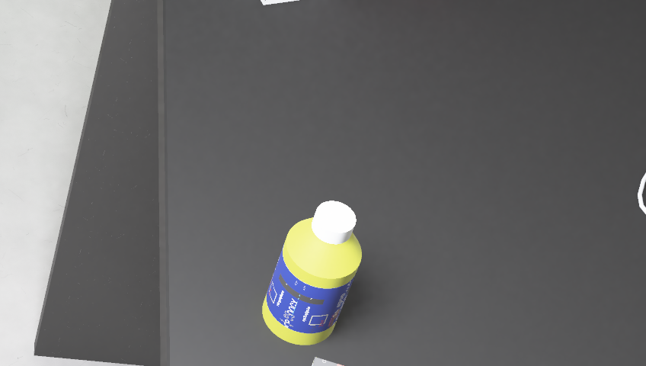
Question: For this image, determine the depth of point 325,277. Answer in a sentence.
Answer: In camera coordinates, point 325,277 has a depth of 1.45 metres.

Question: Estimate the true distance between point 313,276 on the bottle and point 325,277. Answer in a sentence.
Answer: Taking depth into account, point 313,276 on the bottle and point 325,277 are 0.01 metres apart.

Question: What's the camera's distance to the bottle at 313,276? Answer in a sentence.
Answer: In camera coordinates, the bottle at 313,276 has a depth of 1.45 metres.

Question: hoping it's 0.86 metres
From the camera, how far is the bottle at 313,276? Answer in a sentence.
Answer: Measured from the camera, the bottle at 313,276 is 1.45 metres away.

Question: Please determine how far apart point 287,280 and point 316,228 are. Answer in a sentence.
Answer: In the real scene, point 287,280 and point 316,228 are separated by 0.05 metres, point to point.

